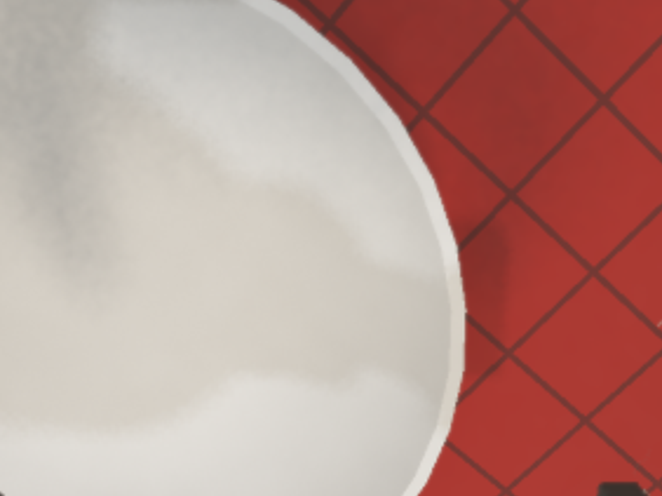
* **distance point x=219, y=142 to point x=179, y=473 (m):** 0.09
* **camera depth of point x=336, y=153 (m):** 0.16
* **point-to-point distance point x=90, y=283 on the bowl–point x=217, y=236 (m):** 0.04
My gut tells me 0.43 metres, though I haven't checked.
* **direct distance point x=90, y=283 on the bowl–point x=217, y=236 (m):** 0.04
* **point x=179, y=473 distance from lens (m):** 0.19
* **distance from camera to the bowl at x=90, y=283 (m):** 0.18
